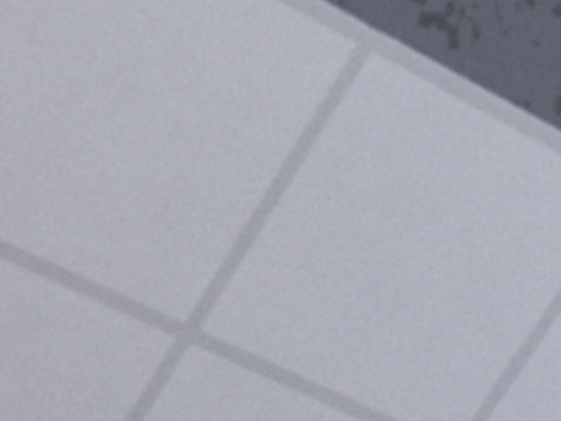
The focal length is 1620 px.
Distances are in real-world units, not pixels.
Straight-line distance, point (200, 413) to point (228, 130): 4 centimeters.
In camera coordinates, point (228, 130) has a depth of 20.4 centimeters.
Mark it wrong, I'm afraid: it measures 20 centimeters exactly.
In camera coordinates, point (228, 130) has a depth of 20 centimeters.
